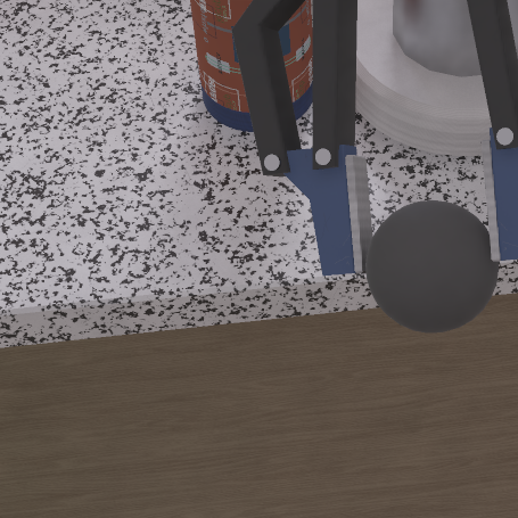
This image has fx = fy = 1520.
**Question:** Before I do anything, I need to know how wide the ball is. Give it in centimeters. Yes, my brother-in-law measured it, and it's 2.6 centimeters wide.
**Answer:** 2.6

